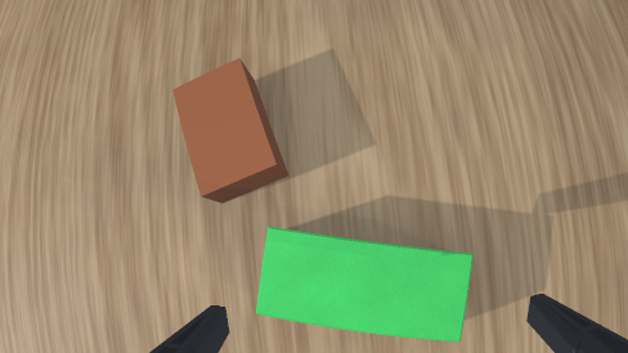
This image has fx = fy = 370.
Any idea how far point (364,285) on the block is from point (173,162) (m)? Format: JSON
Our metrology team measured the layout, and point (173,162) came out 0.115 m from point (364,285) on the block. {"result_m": 0.115}
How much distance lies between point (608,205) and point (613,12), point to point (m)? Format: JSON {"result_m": 0.128}
